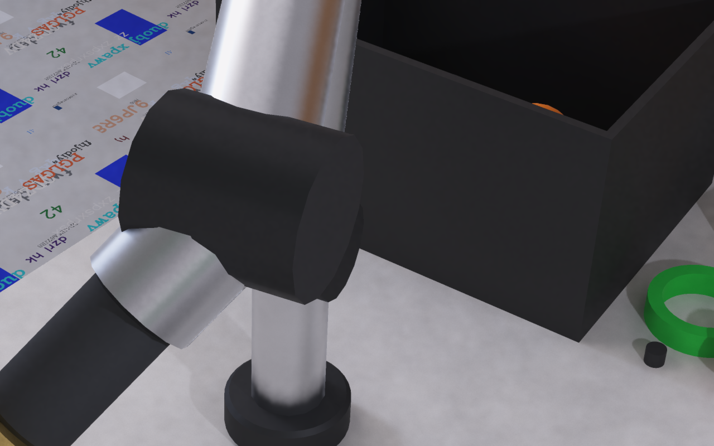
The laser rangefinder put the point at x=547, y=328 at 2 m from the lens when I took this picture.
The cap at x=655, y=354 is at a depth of 1.94 m.
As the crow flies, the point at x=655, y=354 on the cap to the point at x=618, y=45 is 0.47 m.
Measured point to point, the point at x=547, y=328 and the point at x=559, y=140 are 0.26 m apart.
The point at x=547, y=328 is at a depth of 2 m.
